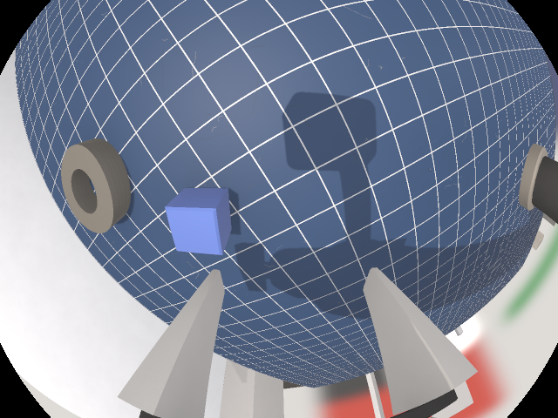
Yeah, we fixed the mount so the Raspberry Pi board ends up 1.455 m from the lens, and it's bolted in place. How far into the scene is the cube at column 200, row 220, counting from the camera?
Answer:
About 0.08 m
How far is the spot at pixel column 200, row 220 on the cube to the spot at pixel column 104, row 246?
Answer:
About 0.135 m
